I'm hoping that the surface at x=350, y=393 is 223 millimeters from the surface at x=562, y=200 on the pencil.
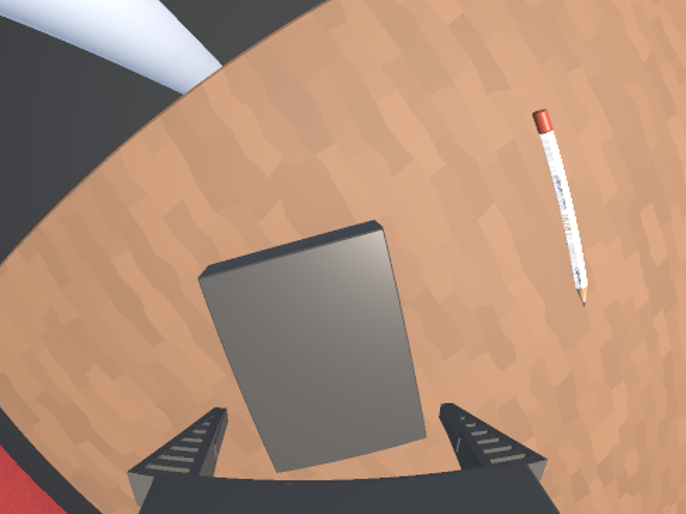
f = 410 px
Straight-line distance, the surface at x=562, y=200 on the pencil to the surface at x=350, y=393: 160 millimeters.
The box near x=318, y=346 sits 200 millimeters from the camera.
